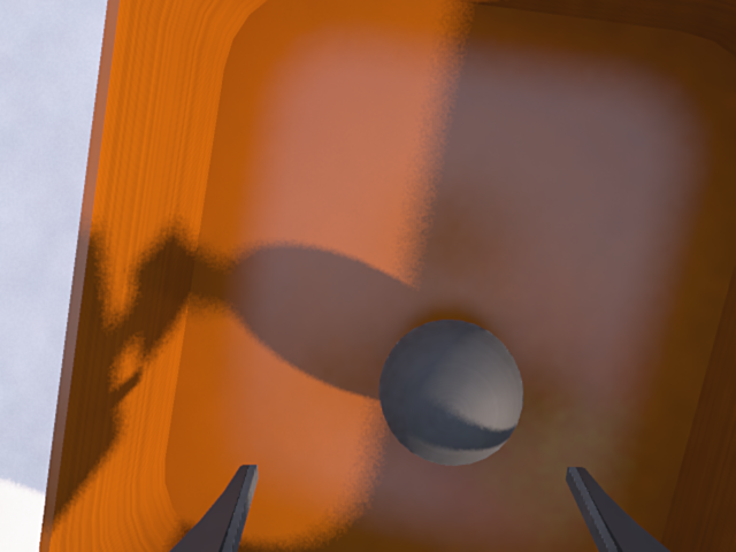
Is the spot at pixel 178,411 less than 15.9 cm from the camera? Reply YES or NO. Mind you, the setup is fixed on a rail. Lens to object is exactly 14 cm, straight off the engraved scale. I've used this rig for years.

YES

